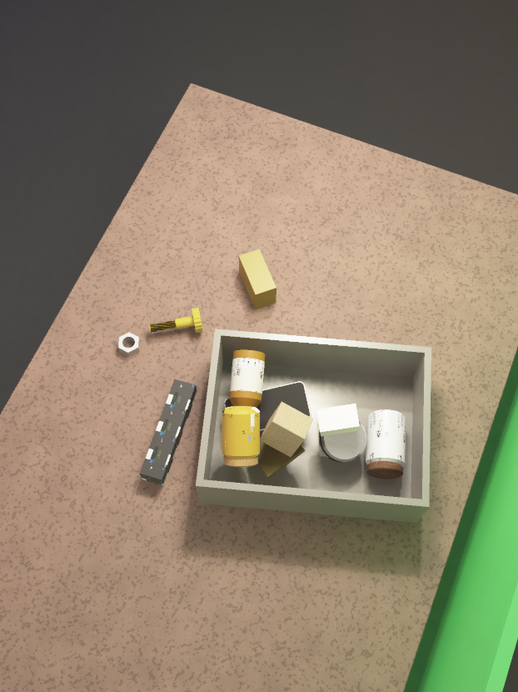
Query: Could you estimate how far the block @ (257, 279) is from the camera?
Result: Looks like 167 centimeters.
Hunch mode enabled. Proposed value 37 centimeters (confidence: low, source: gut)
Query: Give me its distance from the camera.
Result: Roughly 167 centimeters from the viewpoint.
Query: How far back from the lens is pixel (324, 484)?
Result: Around 156 centimeters.
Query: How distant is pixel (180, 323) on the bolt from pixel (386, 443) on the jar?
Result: That's roughly 47 centimeters.
